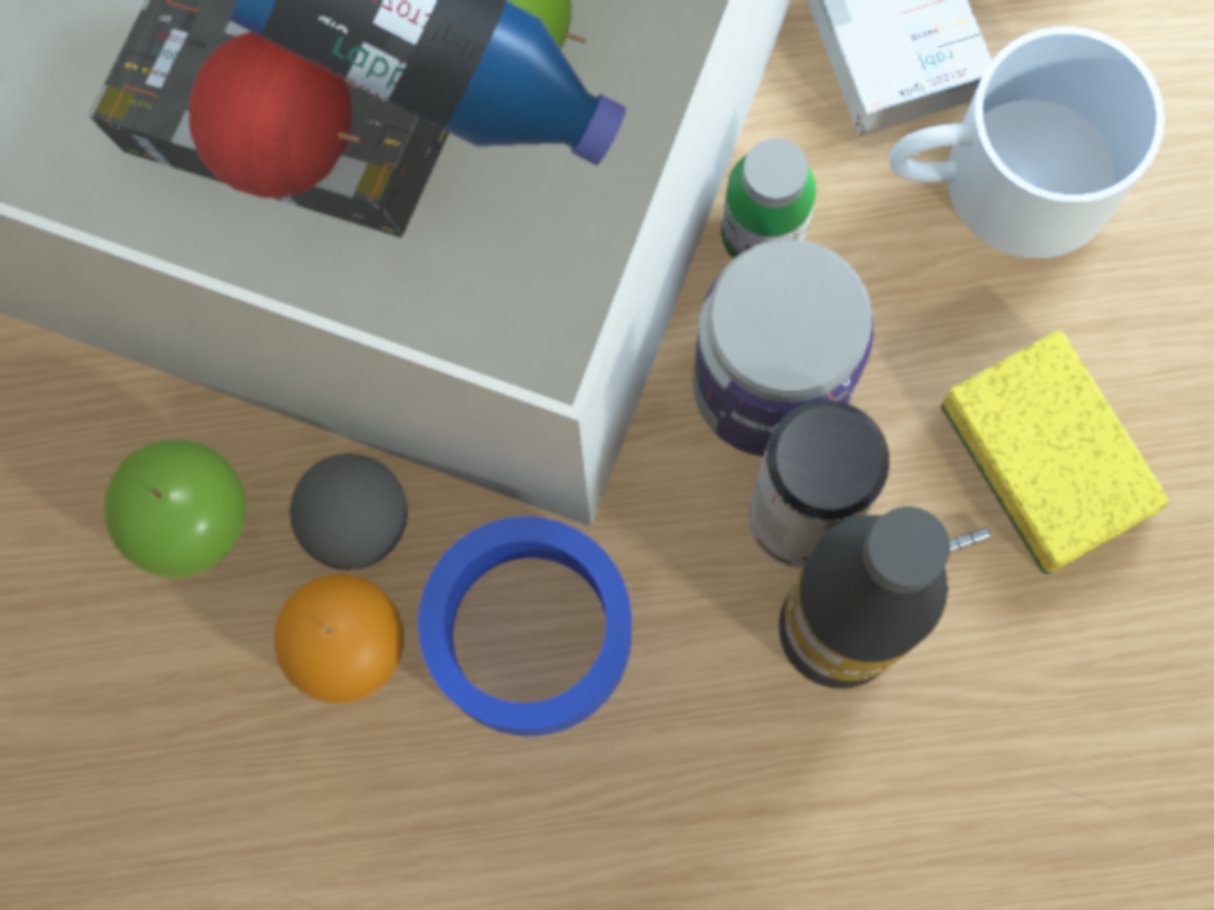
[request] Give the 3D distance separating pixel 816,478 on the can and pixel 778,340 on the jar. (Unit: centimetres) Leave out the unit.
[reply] 7
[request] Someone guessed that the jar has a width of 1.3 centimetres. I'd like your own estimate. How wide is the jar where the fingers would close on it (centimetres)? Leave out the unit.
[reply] 7.2
